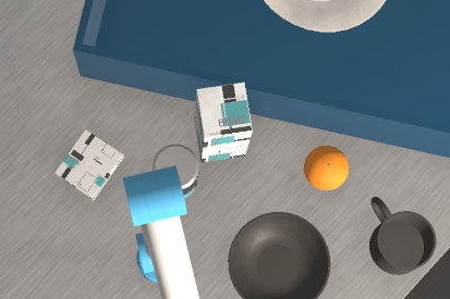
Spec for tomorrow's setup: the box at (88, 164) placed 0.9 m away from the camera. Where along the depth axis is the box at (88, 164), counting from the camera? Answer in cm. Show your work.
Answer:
Actual size ≈ 6.9 cm
Opposite edges: (70, 151), (108, 178)
Size in pixels = √((108 - 70)² + (178 - 151)²) = 47 px
Focal length ≈ 1470 px
Depth = focal length · actual size / size in pixels = 1470 · 6.9 / 47 = 215.8 cm
